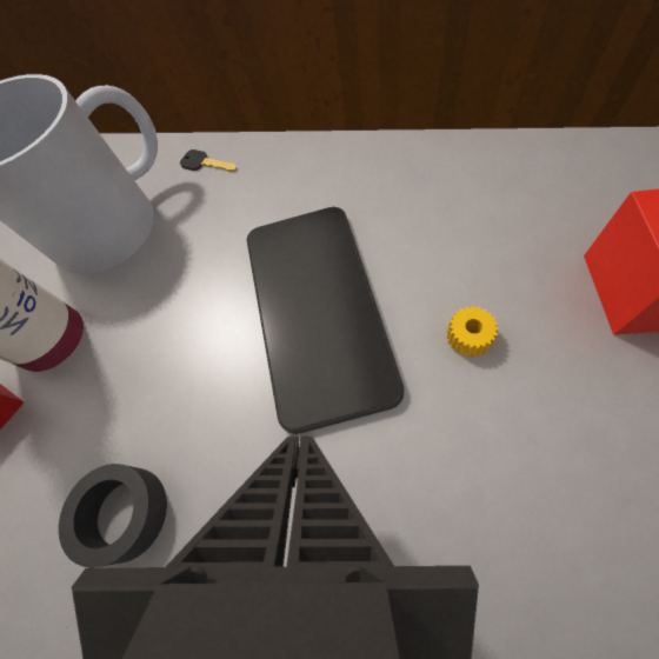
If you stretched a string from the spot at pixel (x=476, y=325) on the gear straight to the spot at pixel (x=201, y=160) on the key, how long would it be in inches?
roughly 10.2 inches
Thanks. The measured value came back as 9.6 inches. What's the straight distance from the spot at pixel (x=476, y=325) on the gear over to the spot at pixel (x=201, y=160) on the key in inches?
9.6 inches
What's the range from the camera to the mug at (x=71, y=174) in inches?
roughly 8.8 inches
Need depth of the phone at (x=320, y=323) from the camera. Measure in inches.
roughly 9 inches
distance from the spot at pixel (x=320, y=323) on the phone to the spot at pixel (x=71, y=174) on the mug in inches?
roughly 6.5 inches
